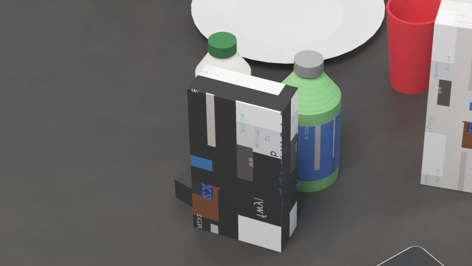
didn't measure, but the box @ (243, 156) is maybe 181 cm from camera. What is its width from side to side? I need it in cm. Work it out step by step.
Distance ≈ 139.9 cm
Edge pixels: (190, 157), (297, 159)
Apparent span = √((297 − 190)² + (159 − 157)²) = 107 px
Focal length ≈ 1430 px
Physical span = distance × apparent span / focal length = 139.9 × 107 / 1430 = 10.5 cm
